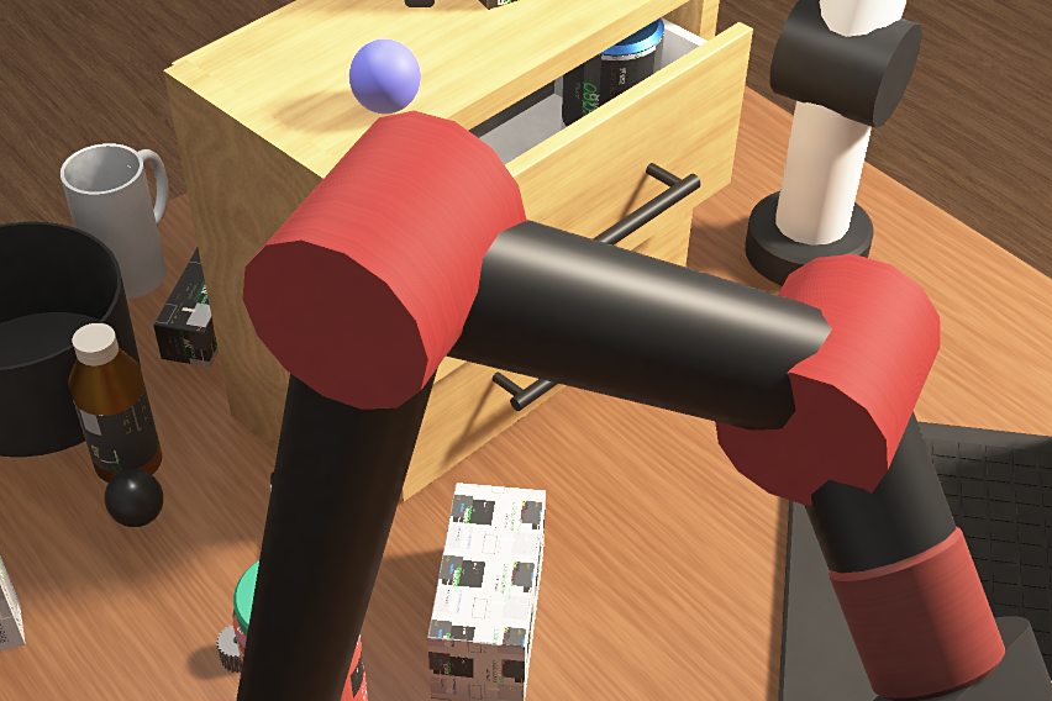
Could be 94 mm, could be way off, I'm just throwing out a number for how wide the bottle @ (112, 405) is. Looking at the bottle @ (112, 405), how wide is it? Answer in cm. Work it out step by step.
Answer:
Depth ≈ 106.9 cm
Opposite edges: (77, 411), (146, 392)
Apparent span = √((146 − 77)² + (411 − 392)²) = 72 px
Focal length ≈ 1480 px
True span = depth × apparent span / focal length = 106.9 × 72 / 1480 = 5.2 cm
